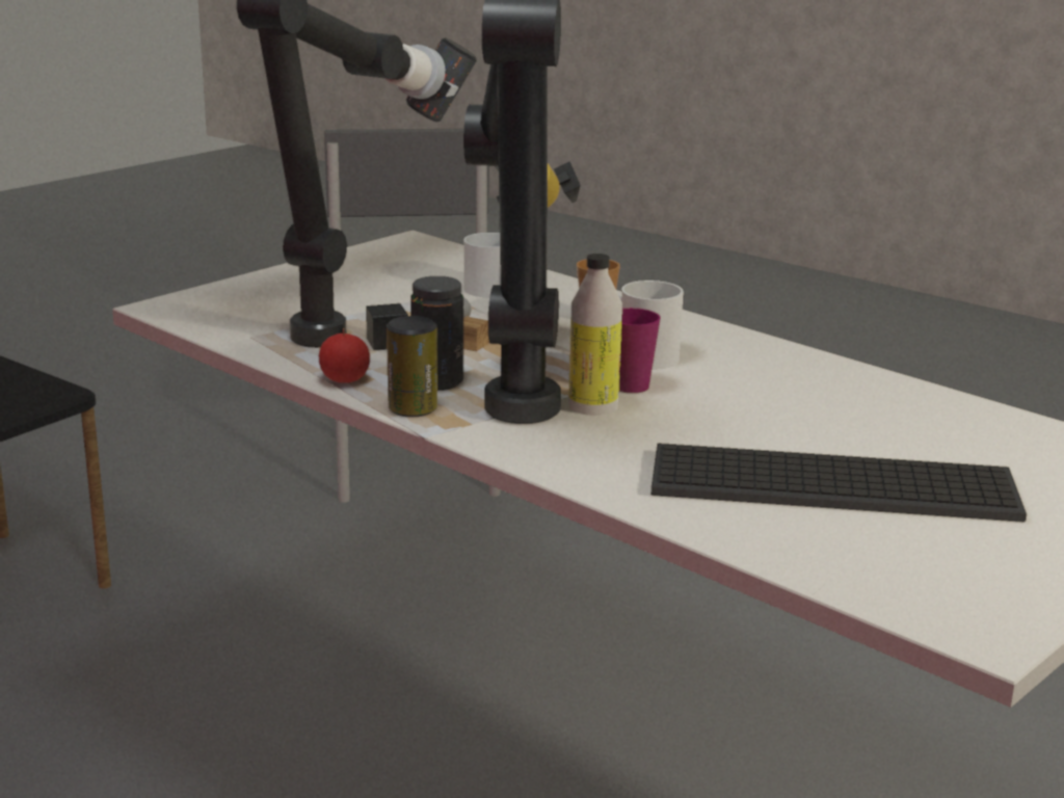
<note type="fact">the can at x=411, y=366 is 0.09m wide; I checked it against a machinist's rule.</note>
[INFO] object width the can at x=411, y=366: 0.09m
